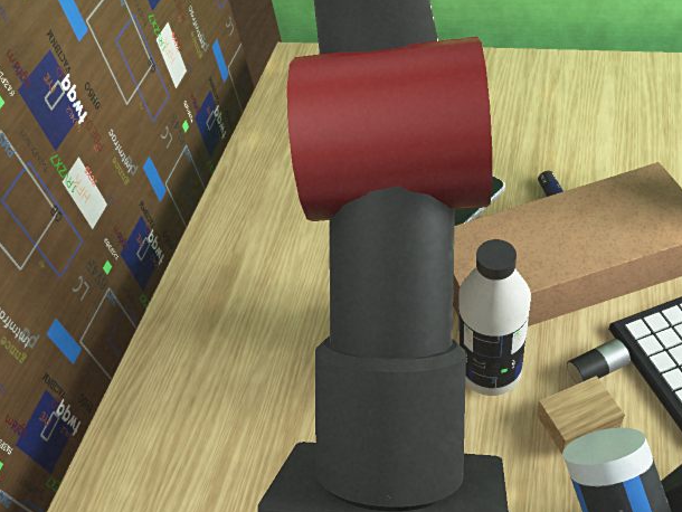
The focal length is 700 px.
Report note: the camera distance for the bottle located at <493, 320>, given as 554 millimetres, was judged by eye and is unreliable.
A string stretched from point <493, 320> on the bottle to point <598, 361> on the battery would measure 142 millimetres.
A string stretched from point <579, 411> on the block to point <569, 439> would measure 28 millimetres.
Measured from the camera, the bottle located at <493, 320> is 555 millimetres away.
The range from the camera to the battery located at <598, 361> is 630 millimetres.
